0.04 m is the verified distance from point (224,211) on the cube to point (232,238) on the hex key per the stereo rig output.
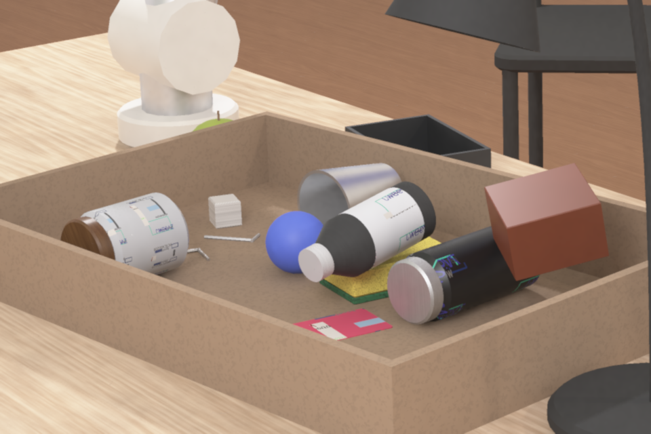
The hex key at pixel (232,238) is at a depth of 1.86 m.
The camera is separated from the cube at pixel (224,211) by 1.89 m.
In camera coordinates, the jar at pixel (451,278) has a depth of 1.62 m.
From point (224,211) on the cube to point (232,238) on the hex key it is 0.04 m.
